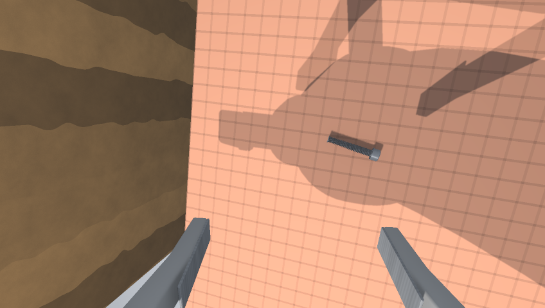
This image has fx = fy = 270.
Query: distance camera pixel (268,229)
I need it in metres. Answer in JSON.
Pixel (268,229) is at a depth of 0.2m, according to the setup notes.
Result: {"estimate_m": 0.2}
